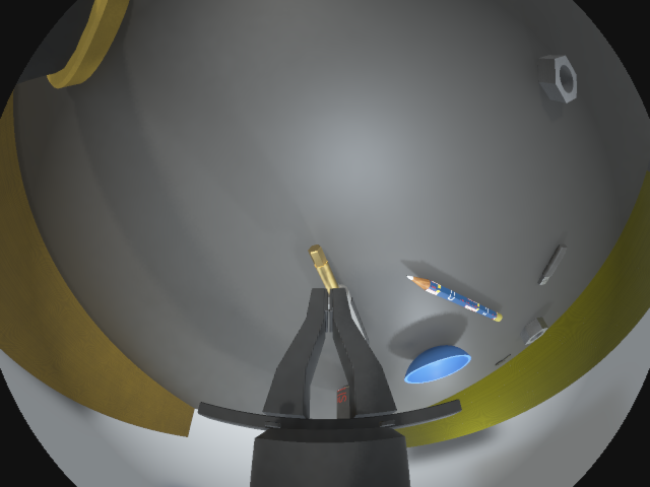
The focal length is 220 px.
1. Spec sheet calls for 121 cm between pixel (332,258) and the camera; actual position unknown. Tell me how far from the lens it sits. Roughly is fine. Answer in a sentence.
Seen from the camera, pixel (332,258) lies at a depth of 12 cm.
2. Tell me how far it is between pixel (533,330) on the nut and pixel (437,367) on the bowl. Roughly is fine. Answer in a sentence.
From pixel (533,330) on the nut to pixel (437,367) on the bowl it is 16 cm.
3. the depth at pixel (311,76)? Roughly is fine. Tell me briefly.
Along the camera's viewing axis, pixel (311,76) is 7 cm out.
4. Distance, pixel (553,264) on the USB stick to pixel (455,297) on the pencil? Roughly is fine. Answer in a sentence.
Taking depth into account, pixel (553,264) on the USB stick and pixel (455,297) on the pencil are 12 cm apart.
